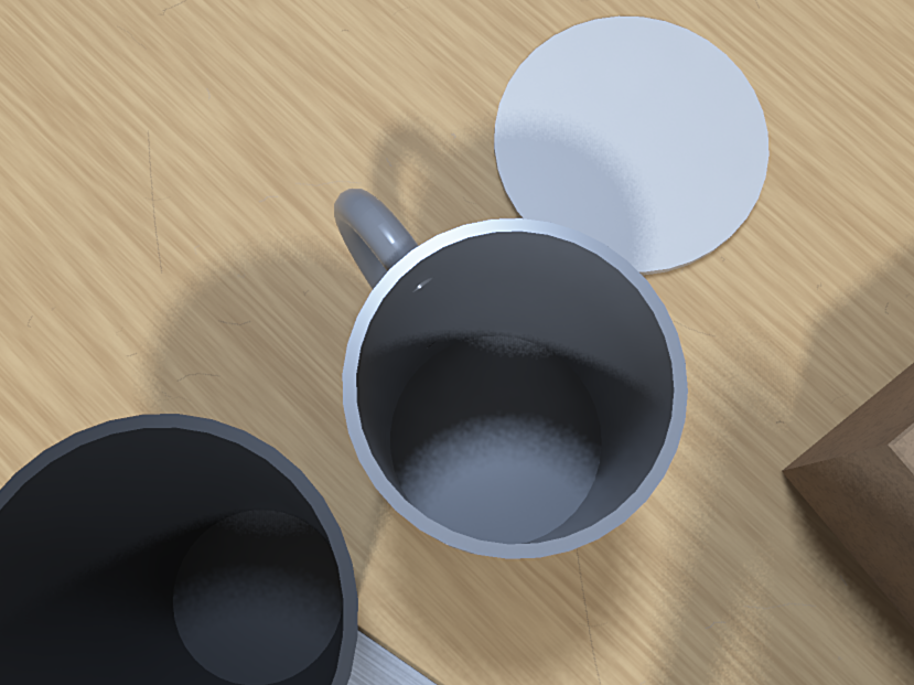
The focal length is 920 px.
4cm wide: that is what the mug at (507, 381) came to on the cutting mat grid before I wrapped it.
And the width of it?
4cm
